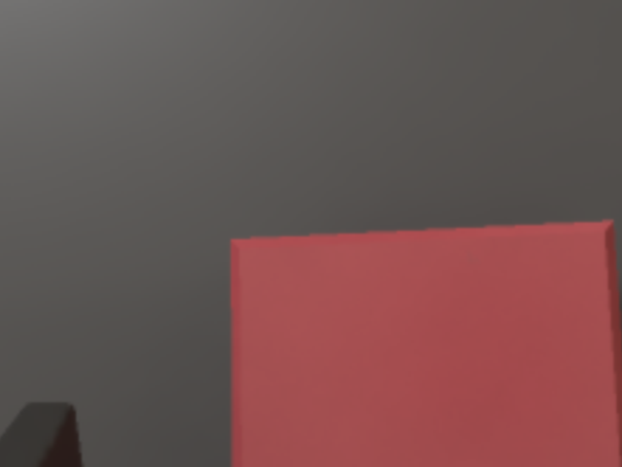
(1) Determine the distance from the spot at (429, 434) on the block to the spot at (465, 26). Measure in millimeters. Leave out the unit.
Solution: 79
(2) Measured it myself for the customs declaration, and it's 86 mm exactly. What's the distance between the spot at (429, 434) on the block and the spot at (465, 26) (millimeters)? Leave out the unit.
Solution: 86
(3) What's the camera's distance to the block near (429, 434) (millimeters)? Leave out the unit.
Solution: 154
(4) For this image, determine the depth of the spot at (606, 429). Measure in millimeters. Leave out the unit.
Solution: 151
